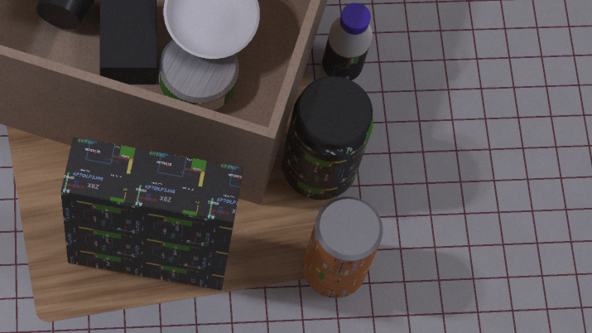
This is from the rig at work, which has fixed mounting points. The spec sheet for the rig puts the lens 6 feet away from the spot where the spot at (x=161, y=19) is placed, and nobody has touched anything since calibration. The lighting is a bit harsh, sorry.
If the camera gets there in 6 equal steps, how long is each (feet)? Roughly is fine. 1
